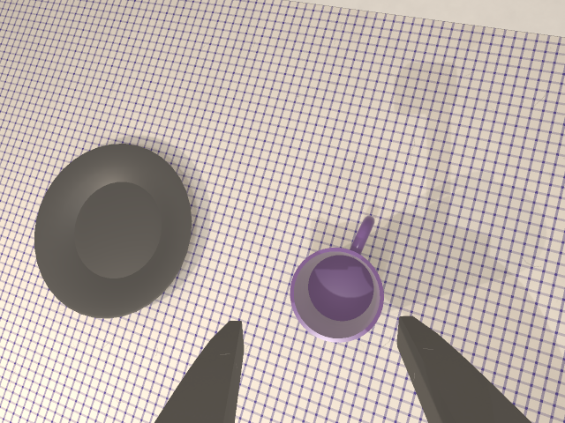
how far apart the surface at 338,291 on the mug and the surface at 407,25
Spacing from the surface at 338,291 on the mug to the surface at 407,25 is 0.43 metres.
0.43 metres
